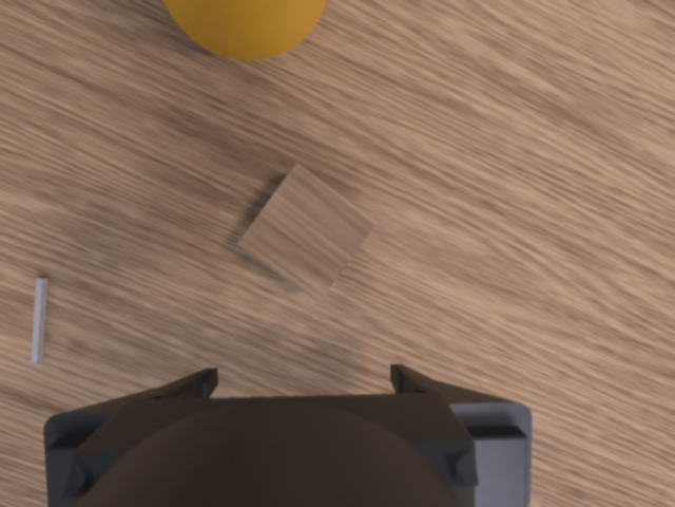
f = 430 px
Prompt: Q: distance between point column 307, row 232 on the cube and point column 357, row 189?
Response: They're about 2 inches apart.

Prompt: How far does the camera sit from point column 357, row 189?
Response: Point column 357, row 189 sits about 8.1 inches away.

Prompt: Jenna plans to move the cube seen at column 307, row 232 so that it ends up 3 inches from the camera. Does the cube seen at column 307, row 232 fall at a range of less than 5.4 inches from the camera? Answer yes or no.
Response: no

